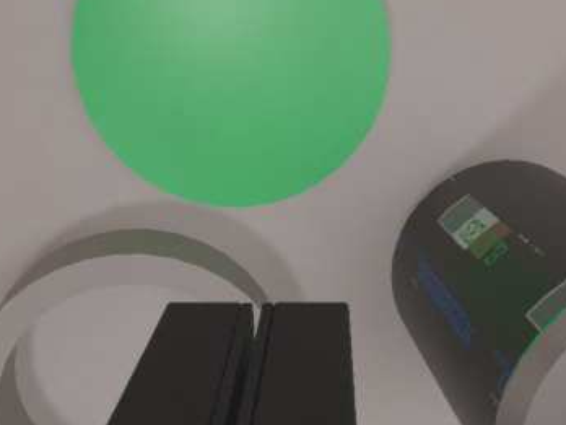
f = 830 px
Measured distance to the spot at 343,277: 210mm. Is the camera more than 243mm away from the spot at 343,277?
nope

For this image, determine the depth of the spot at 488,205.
Depth: 174mm.

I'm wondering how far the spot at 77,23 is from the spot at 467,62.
I get 90mm.

